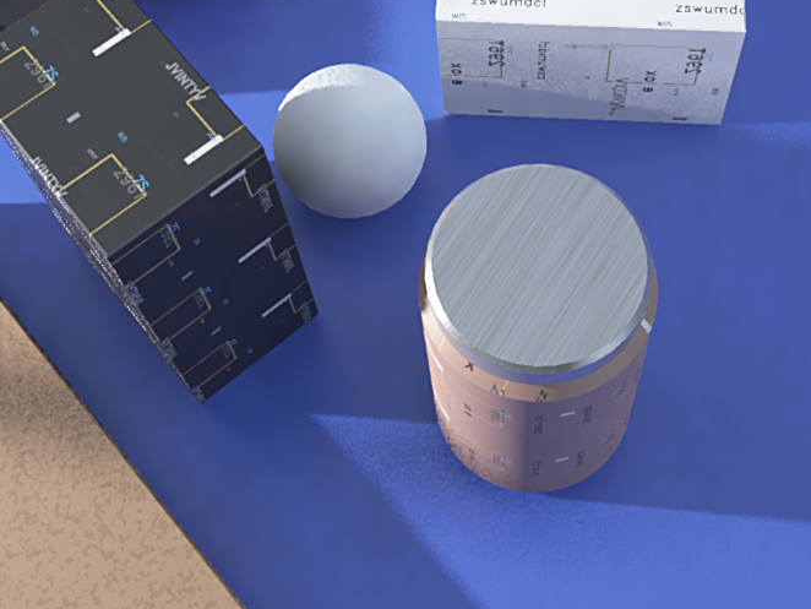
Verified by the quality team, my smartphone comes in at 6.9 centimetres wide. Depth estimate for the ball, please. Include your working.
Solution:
Physical span ≈ 6.5 cm
Edges: (295, 87), (404, 195)
Span in the image = sqrt((404 - 295)^2 + (195 - 87)^2) = 153 px
Focal length ≈ 1400 px
Distance = focal length * physical span / span in the image = 1400 * 6.5 / 153 = 59.5 cm
